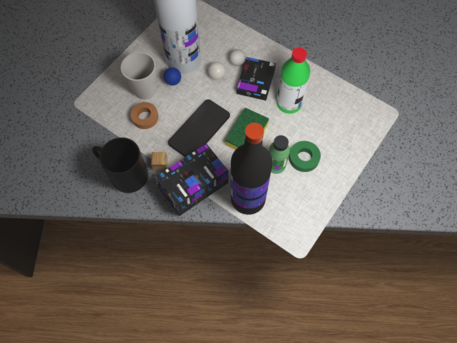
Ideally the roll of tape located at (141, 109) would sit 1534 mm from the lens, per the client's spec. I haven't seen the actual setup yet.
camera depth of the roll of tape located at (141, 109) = 1104 mm.
